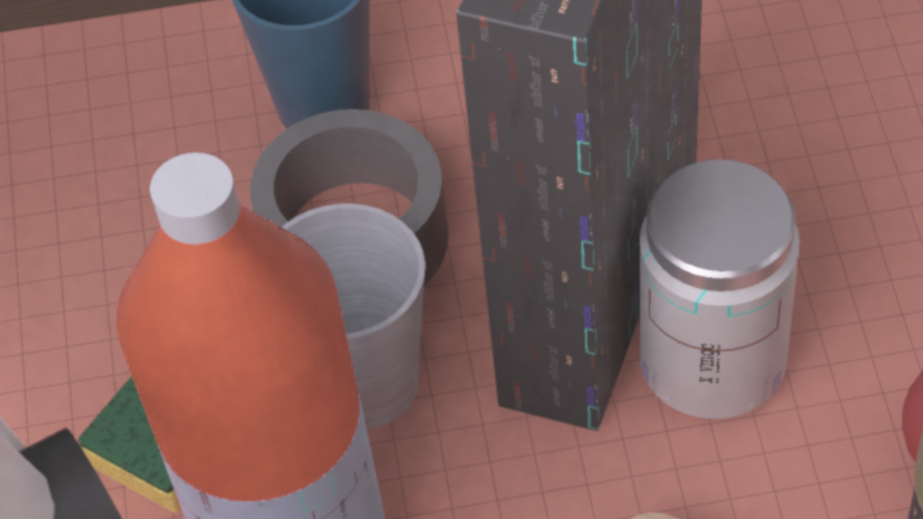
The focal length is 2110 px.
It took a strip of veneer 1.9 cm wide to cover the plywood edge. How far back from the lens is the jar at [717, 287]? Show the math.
True size ≈ 7.4 cm
Opposite edges: (640, 288), (794, 288)
Size in pixels = 794 - 640 = 154 px
Distance = focal length × true size / size in pixels = 2110 × 7.4 / 154 = 101.4 cm
